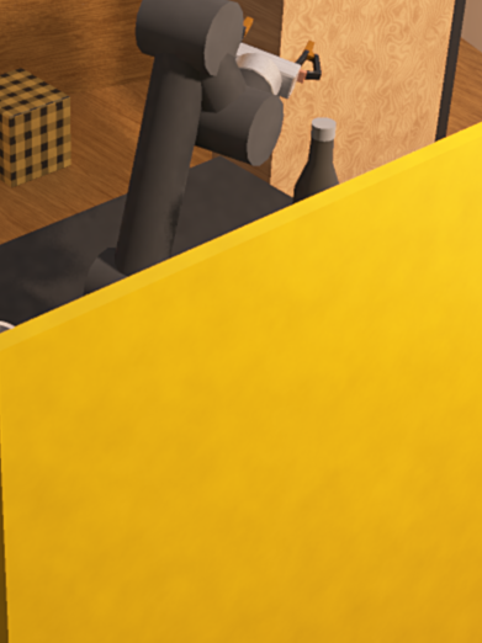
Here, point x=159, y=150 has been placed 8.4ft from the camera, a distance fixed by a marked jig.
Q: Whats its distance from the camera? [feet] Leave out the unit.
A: 8.4
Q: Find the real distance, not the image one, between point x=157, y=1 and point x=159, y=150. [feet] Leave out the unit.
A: 0.7
